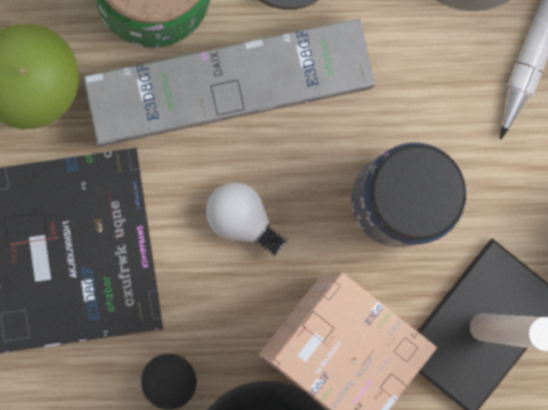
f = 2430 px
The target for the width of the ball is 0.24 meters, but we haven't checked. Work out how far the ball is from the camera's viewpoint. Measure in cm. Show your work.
True size ≈ 3.6 cm
Opposite edges: (141, 381), (196, 381)
Size in the image = 196 - 141 = 55 px
Depth = focal length · true size / size in the image = 2430 · 3.6 / 55 = 159.1 cm
